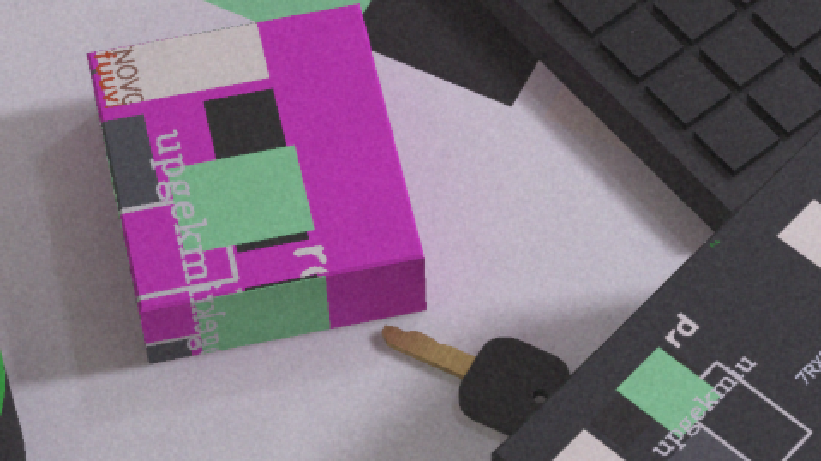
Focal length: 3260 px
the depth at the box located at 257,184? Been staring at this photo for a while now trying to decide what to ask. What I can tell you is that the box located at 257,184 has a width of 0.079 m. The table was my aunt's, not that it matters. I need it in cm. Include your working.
Actual size = 7.9 cm (from the question)
Edges: (119, 209), (396, 153)
Size in pixels = sqrt((396 - 119)^2 + (209 - 153)^2) = 283 px
Distance = focal length * actual size / size in pixels = 3260 * 7.9 / 283 = 91.0 cm
